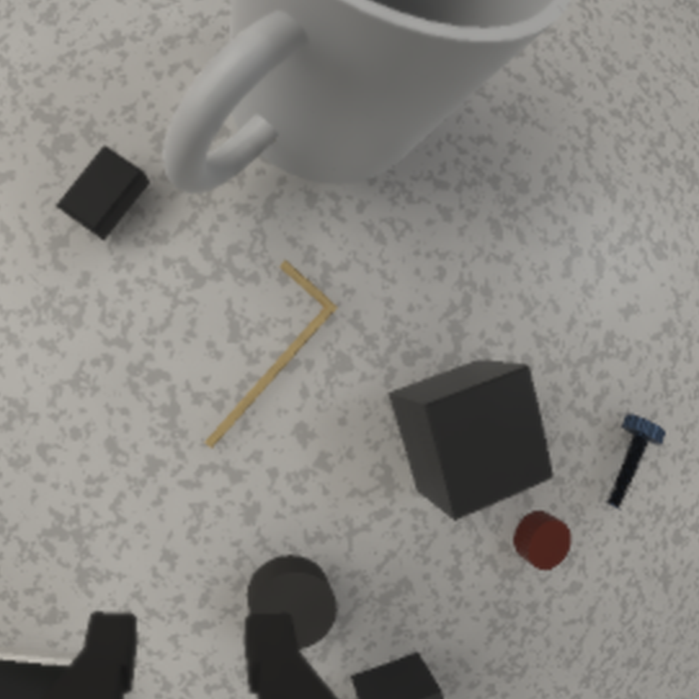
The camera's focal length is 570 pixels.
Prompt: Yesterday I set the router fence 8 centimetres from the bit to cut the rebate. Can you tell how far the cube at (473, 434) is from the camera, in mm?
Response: 168 mm.

